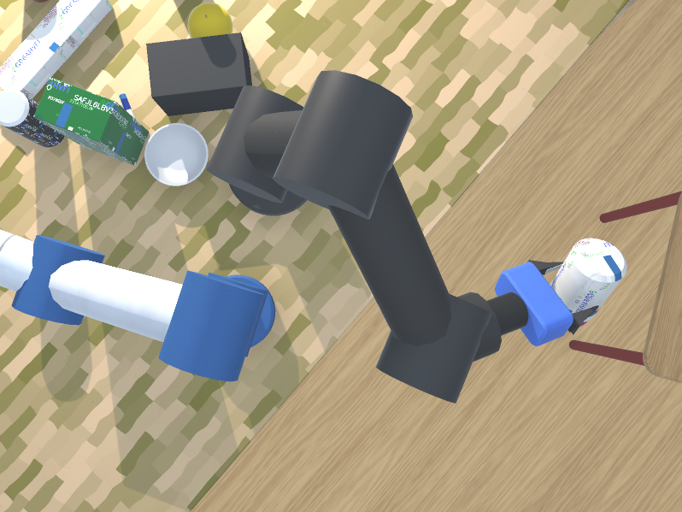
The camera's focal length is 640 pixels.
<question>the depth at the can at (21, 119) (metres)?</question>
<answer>about 0.863m</answer>
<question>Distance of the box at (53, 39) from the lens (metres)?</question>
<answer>about 0.964m</answer>
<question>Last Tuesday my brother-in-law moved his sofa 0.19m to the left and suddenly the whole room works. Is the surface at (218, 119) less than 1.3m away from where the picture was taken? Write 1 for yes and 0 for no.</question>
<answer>1</answer>
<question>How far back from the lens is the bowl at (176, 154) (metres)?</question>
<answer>about 0.994m</answer>
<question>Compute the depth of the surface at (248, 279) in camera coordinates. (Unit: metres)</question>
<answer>about 0.955m</answer>
